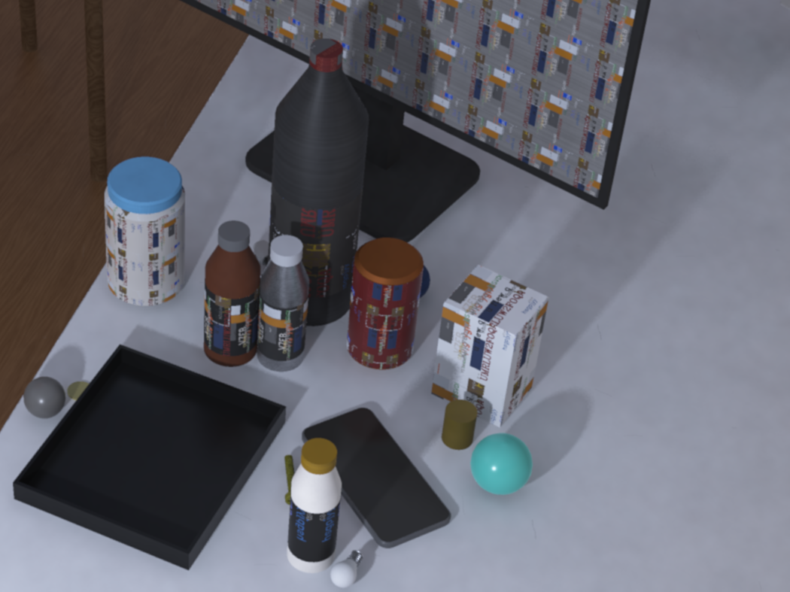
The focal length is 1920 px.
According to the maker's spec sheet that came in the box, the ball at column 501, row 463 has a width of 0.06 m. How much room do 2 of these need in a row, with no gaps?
That would be 0.12 m.
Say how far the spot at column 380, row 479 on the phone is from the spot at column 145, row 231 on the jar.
Straight line: 0.36 m.
